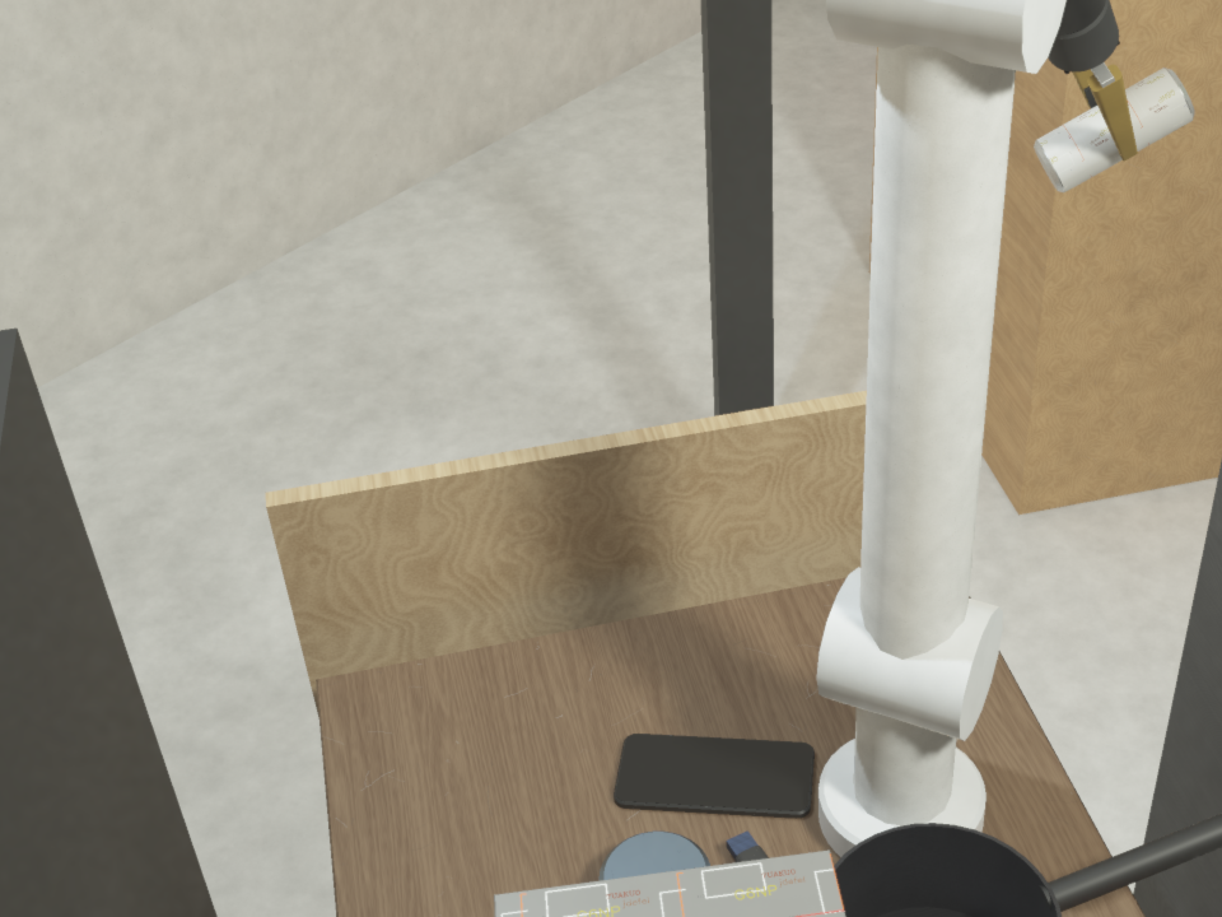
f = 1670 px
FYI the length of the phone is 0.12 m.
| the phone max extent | 0.12 m. |
